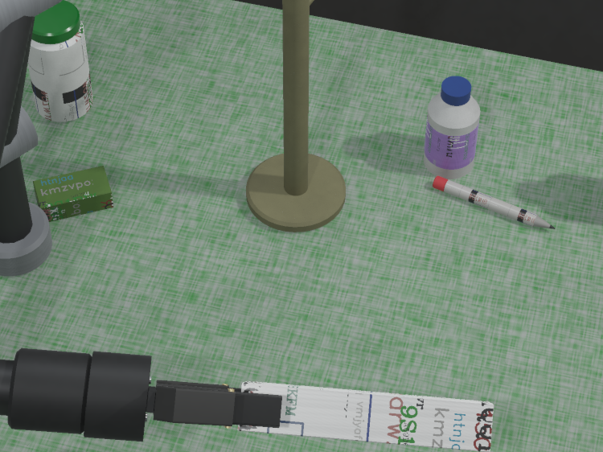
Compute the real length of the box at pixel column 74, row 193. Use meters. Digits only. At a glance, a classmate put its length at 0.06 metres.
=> 0.07
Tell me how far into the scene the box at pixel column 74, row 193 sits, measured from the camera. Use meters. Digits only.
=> 1.57
